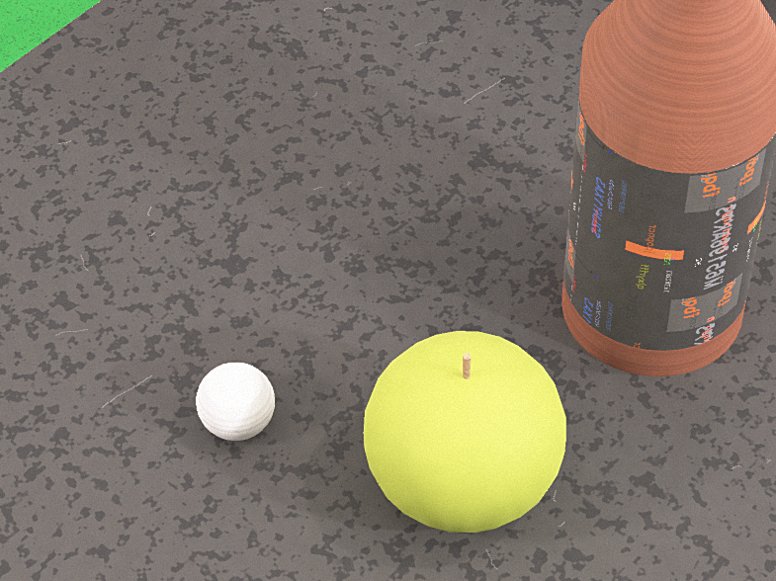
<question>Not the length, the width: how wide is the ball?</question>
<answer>2.5 cm.</answer>
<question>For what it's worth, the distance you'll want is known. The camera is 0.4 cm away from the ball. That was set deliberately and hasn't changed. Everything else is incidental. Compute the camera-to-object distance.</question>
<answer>0.4 cm can't be right. It looks like about 69.5 cm.</answer>
